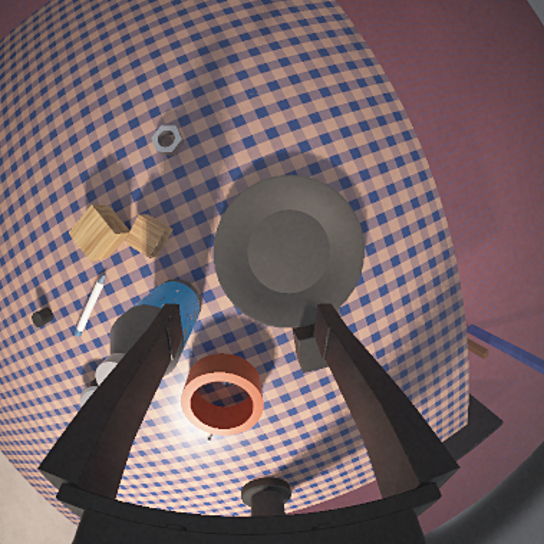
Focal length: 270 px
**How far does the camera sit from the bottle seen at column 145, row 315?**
The camera is 18.8 centimeters from the bottle seen at column 145, row 315.

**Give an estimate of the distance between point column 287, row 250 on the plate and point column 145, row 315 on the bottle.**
That's roughly 17.9 centimeters.

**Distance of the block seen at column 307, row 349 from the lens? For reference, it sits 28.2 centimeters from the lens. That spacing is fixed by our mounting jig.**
The camera is 28.2 centimeters from the block seen at column 307, row 349.

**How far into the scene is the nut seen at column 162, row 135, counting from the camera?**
25.6 centimeters from the camera.

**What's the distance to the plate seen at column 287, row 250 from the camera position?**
Depth: 29.6 centimeters.

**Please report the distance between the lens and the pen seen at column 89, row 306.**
That's 27.7 centimeters.

